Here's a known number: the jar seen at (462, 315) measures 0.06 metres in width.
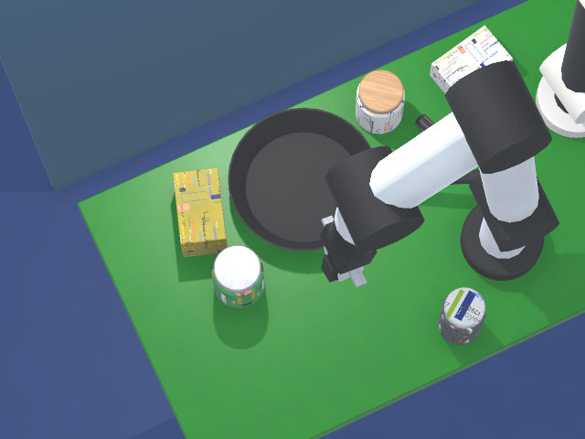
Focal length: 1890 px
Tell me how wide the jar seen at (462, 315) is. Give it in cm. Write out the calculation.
Real size ≈ 6.0 cm (from the question)
No estimate is needed, so the answer is 6.0 cm.
